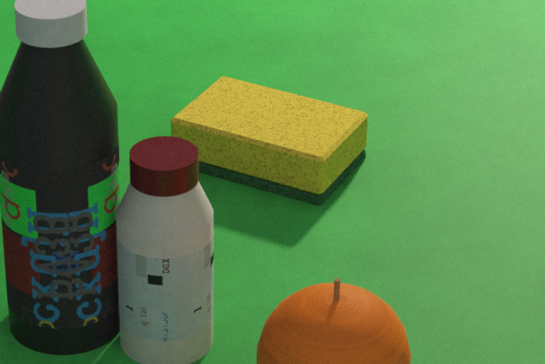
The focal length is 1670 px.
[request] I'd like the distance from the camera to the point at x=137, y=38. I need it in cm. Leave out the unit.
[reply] 104
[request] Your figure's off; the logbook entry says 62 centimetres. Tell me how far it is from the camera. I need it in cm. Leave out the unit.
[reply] 62
